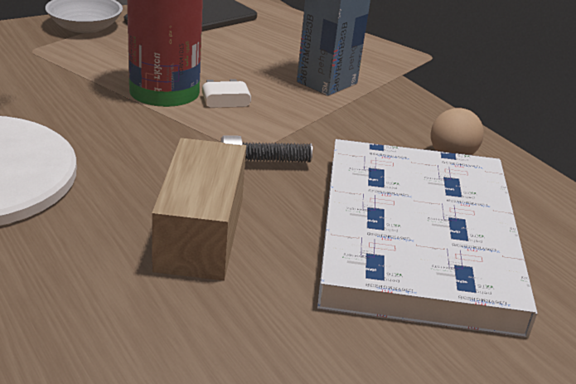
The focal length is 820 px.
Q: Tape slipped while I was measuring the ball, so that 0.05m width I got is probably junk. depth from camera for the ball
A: I'd estimate 0.659m.
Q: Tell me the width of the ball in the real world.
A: Roughly 0.041m.
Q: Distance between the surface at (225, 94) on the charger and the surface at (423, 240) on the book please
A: About 0.265m apart.
